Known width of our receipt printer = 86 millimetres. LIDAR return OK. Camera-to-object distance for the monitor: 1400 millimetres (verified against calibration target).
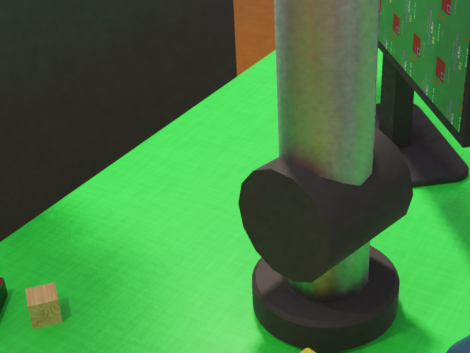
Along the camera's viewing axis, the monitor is 1400 millimetres out.
